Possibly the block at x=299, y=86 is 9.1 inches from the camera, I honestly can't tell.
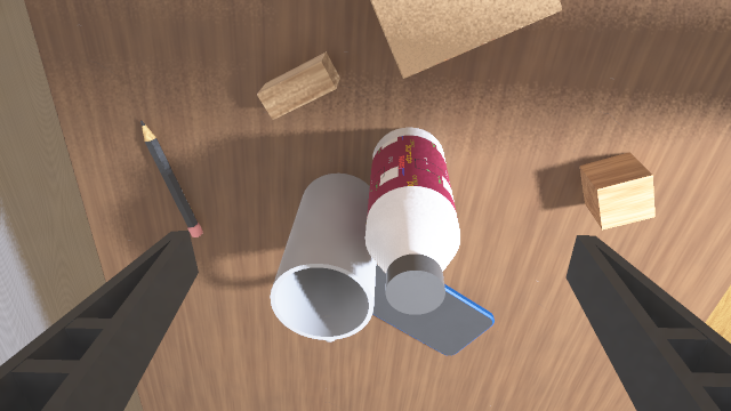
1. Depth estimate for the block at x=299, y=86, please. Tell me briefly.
Looks like 12 inches.
